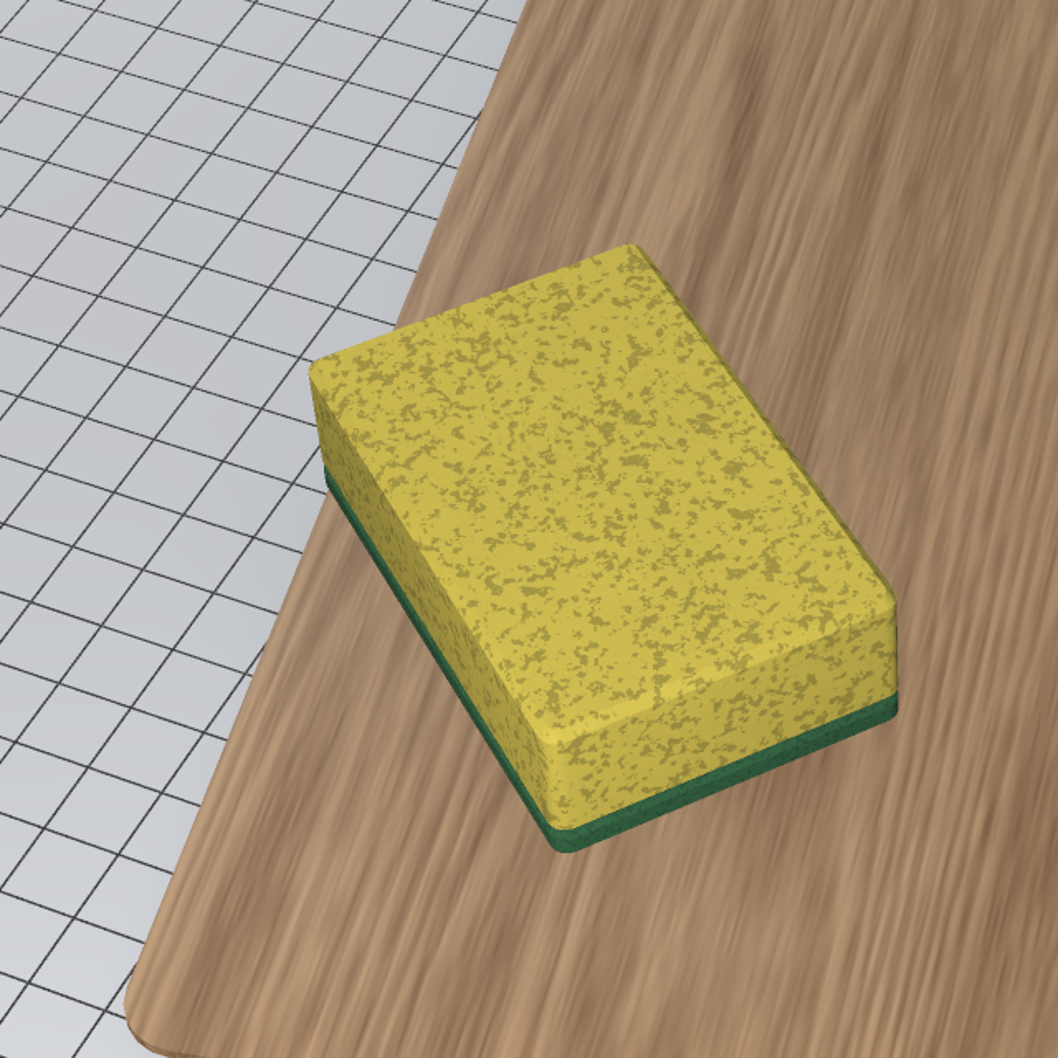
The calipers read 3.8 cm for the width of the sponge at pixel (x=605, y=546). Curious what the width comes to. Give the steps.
Real size = 3.8 cm (your figure)
There's nothing to calculate: the width is 3.8 cm.
